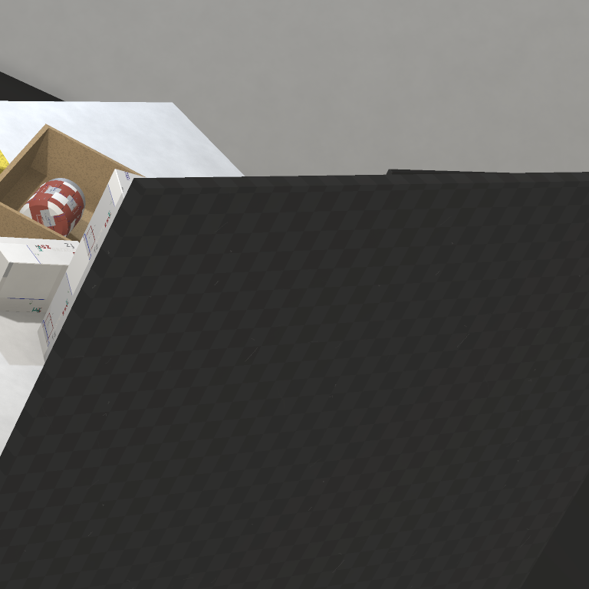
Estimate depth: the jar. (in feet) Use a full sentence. The jar sits 15.2 feet from the camera.
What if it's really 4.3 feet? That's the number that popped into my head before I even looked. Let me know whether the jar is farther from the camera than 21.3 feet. no
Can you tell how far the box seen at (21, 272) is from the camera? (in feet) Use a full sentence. The distance between the lens and the box seen at (21, 272) is 14.6 feet.
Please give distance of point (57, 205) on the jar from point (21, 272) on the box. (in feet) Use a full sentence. The direct distance between point (57, 205) on the jar and point (21, 272) on the box works out to 0.7 feet.
